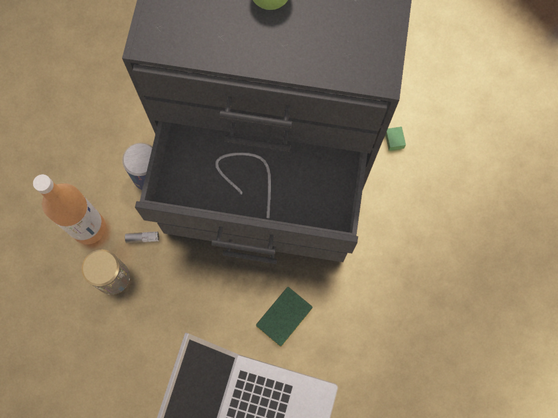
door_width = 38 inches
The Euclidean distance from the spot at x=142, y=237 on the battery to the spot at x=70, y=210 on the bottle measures 8 inches.
